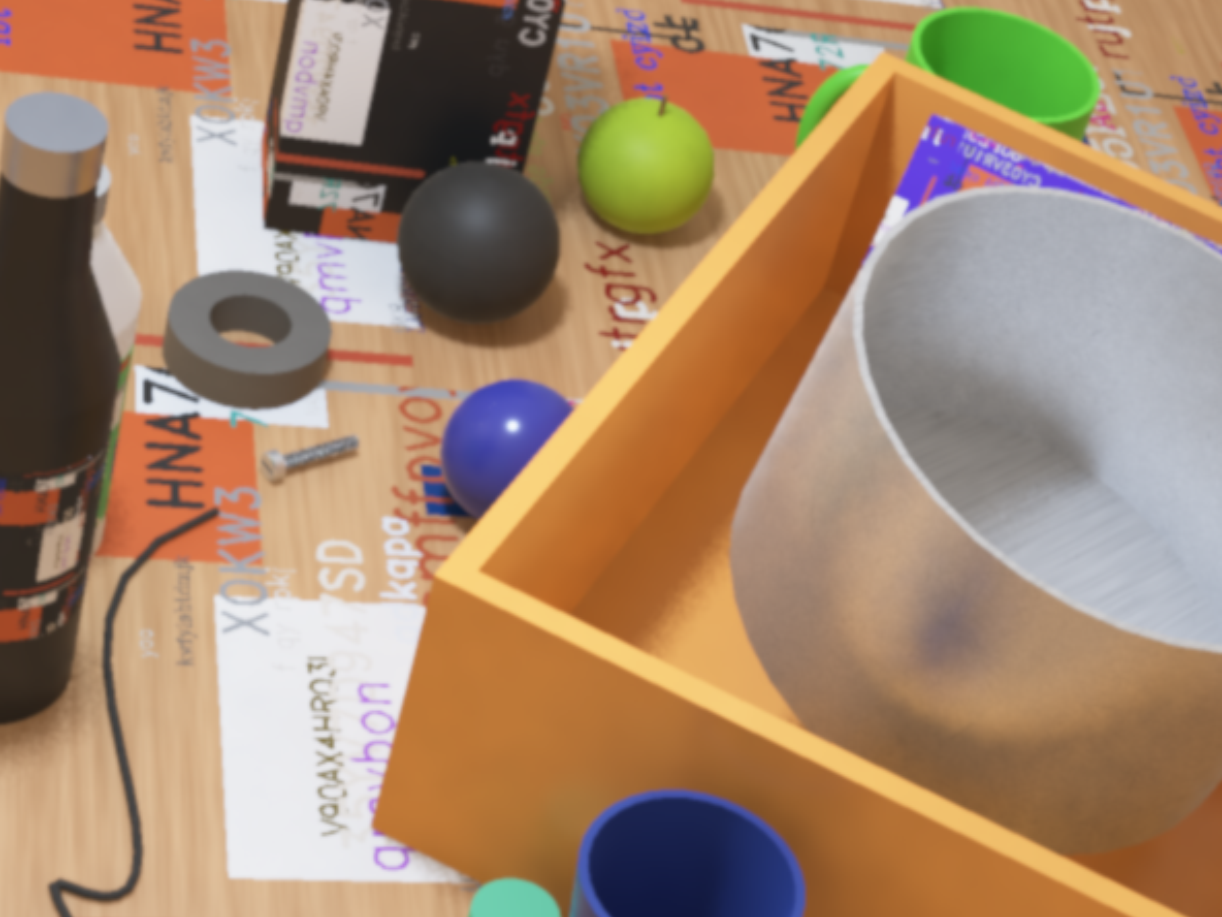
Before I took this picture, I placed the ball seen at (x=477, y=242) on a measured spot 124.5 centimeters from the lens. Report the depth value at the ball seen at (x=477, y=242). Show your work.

Distance = 124.5 cm (your figure)
No estimate is needed, so the answer is 124.5 cm.
